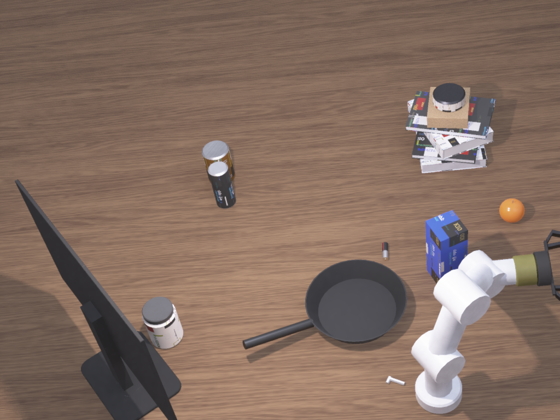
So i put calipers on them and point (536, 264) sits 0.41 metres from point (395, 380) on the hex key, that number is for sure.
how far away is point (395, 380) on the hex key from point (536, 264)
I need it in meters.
0.41

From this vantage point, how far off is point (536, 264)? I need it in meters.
2.11

